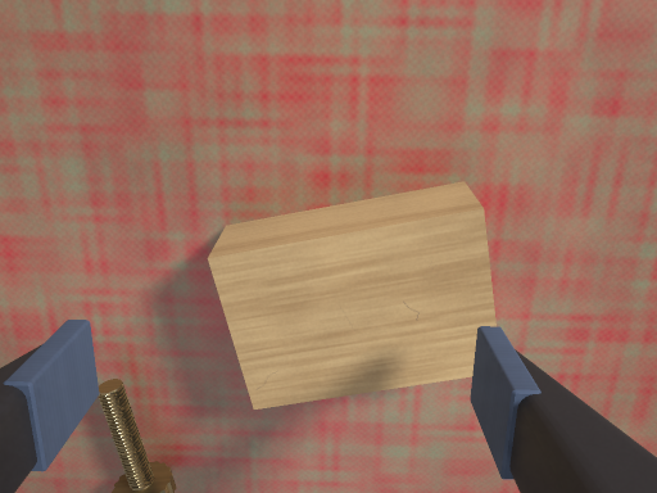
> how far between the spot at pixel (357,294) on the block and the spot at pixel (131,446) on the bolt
9.1 centimeters
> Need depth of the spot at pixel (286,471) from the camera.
19.5 centimeters
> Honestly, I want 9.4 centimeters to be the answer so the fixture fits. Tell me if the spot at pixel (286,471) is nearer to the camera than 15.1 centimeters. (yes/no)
no
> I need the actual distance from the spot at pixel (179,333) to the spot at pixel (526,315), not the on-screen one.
10.5 centimeters
